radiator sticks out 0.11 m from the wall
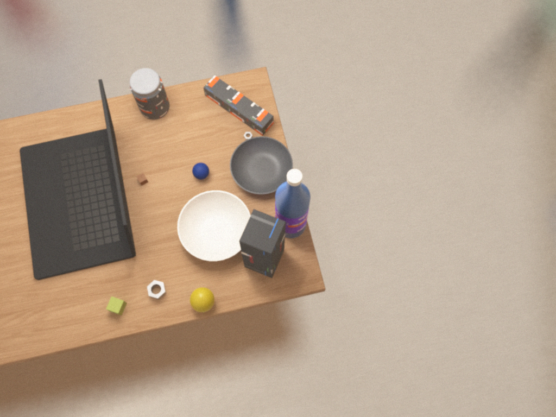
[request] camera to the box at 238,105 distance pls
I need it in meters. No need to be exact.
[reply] 1.5
